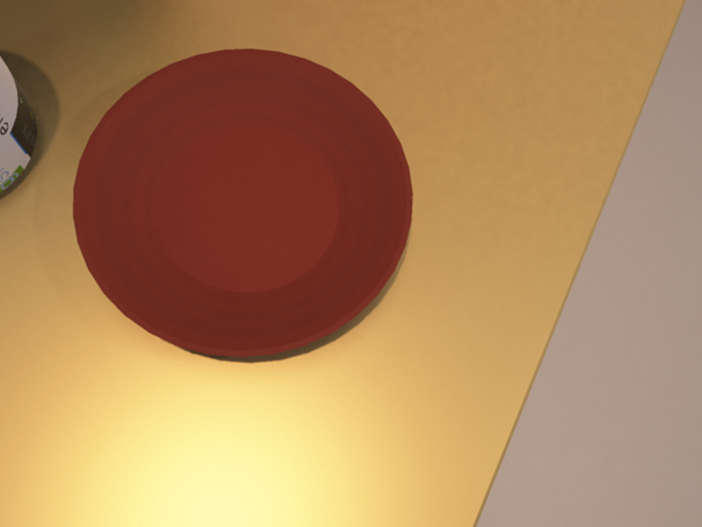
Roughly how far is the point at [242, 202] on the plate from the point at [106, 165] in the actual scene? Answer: 0.069 meters
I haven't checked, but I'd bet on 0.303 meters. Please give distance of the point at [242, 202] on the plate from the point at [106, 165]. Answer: 0.069 meters
